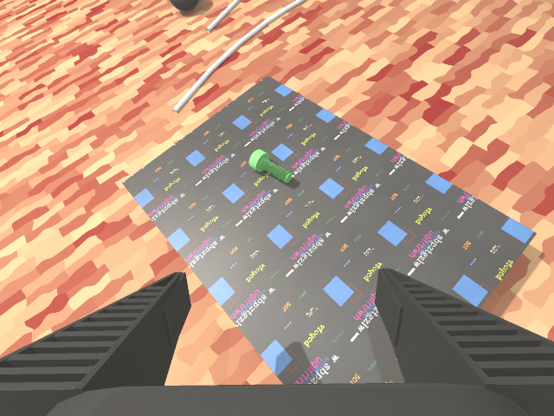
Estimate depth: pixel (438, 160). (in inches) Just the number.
9.1

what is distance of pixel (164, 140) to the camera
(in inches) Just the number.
11.3

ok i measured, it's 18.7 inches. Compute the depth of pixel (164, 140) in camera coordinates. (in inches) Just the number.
18.7

